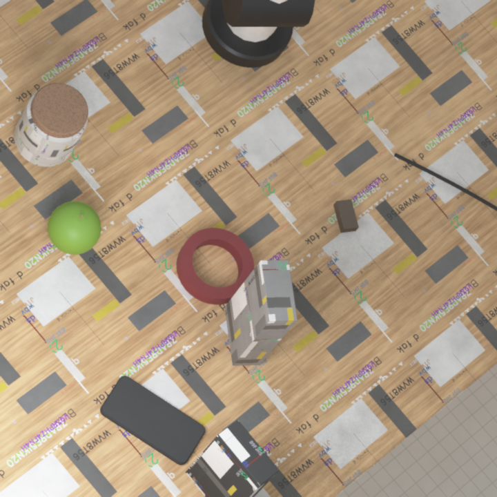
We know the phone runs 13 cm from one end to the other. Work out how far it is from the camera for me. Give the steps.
Actual size: about 13.0 cm (given)
Edge pixels: (110, 393), (195, 447)
Size in the image = sqrt((195 - 110)^2 + (447 - 393)^2) = 101 px
Focal length: about 2830 px
Distance = focal length * actual size / size in the image = 2830 * 13.0 / 101 = 364.3 cm
